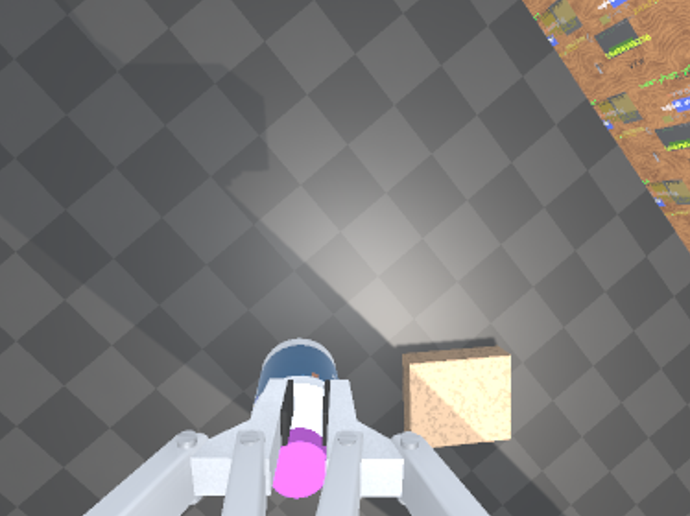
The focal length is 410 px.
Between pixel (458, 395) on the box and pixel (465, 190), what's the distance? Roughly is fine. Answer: 16 centimeters
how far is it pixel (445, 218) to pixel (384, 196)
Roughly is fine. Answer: 5 centimeters
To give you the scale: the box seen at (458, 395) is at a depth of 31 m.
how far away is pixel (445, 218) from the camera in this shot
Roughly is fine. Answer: 32 centimeters
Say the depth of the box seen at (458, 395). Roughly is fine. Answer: That 31 m doesn't fit this picture. I'd estimate 31 centimeters.
